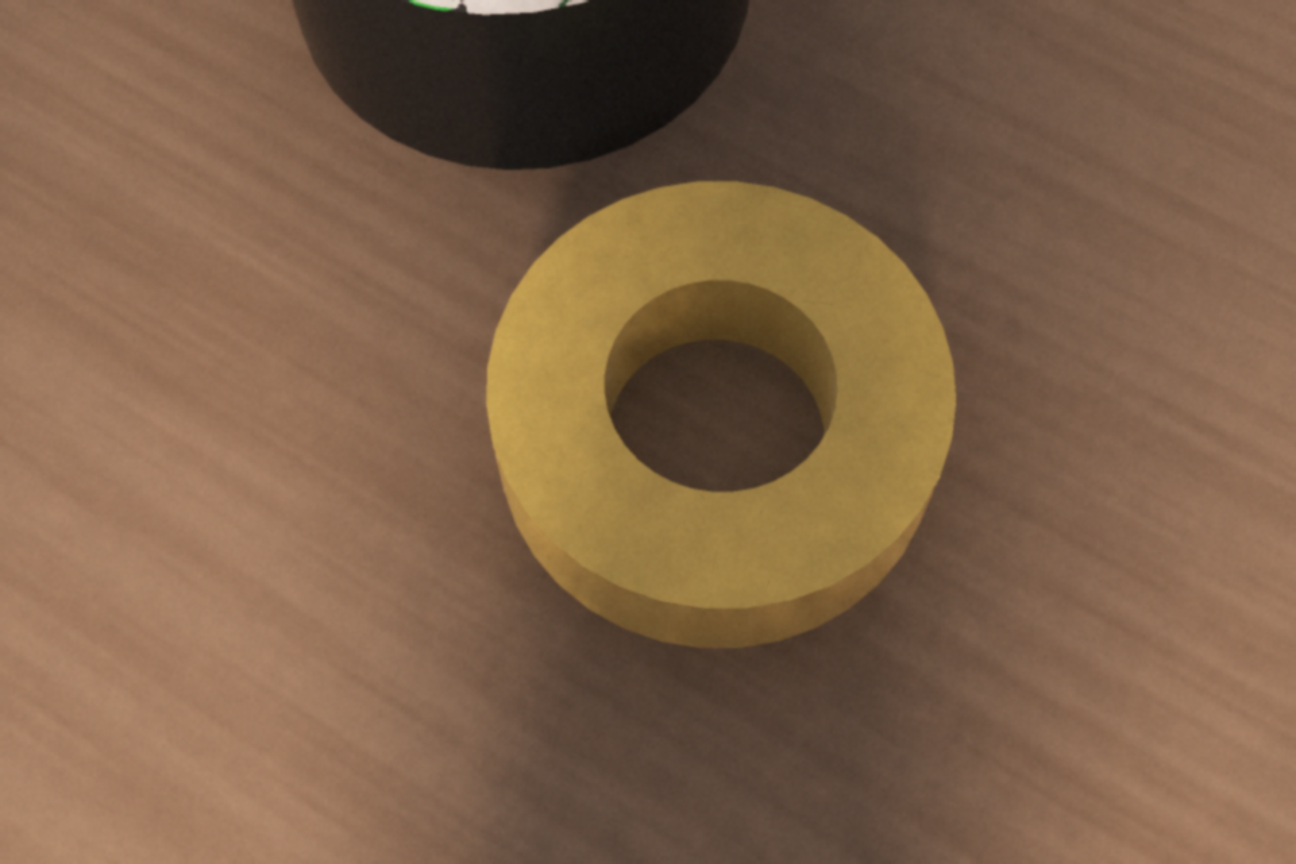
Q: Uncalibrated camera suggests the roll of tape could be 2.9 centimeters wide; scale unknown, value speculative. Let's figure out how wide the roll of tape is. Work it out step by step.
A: Depth ≈ 22.7 cm
Edges: (494, 451), (953, 375)
Apparent size = sqrt((953 - 494)^2 + (451 - 375)^2) = 465 px
Focal length ≈ 1670 px
True size = depth * apparent size / focal length = 22.7 * 465 / 1670 = 6.3 cm
